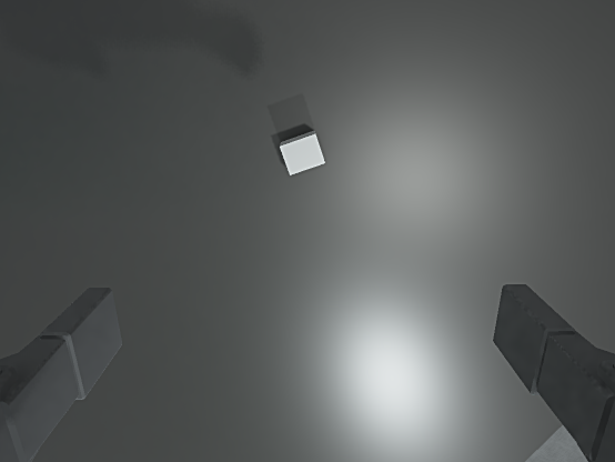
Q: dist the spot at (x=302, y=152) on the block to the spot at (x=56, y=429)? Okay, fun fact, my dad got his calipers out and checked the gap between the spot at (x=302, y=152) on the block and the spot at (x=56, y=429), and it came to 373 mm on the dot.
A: 373 mm
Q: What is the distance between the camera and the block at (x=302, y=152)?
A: 299 mm
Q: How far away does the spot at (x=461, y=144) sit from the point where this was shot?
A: 322 mm
